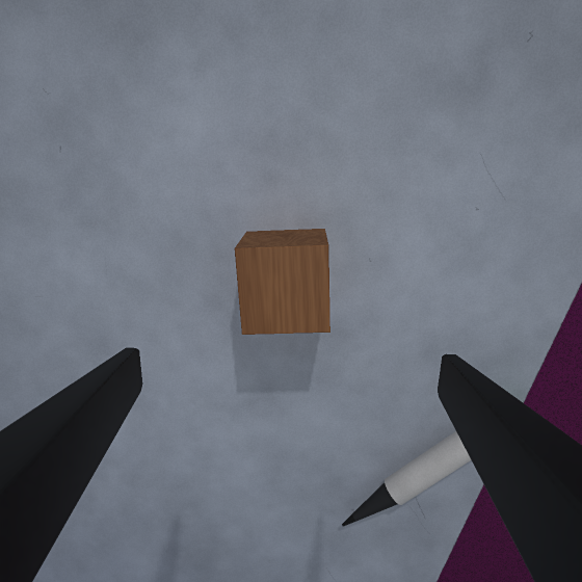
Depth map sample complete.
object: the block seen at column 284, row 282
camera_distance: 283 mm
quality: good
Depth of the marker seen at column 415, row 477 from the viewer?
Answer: about 374 mm
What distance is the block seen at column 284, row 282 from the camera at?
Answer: 283 mm
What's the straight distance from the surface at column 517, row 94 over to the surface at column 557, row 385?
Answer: about 1623 mm
